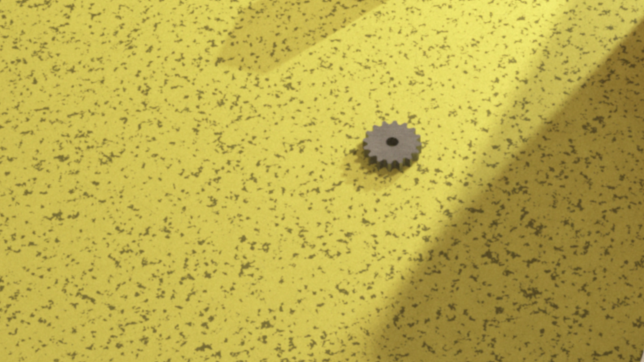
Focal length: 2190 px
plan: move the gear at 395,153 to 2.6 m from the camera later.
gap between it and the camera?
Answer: About 1.9 m from the camera.
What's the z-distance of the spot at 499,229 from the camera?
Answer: Close to 1.85 m.
